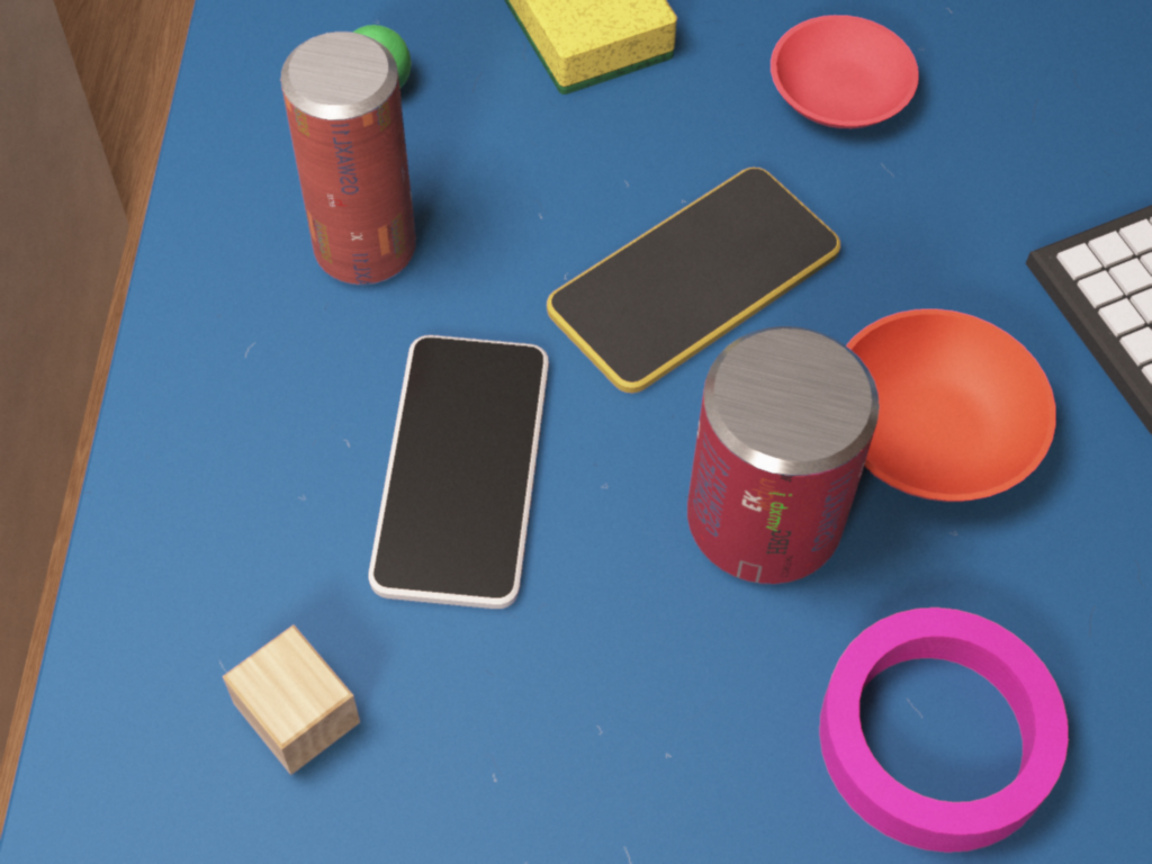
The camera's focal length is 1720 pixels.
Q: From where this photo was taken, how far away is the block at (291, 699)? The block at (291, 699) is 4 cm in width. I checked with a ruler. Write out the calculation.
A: Physical span ~ 4.0 cm (given)
Opposite edges: (255, 728), (329, 668)
Apparent span = sqrt((329 - 255)**2 + (728 - 668)**2) = 95 px
Depth = focal length * physical span / apparent span = 1720 * 4.0 / 95 = 72.4 cm
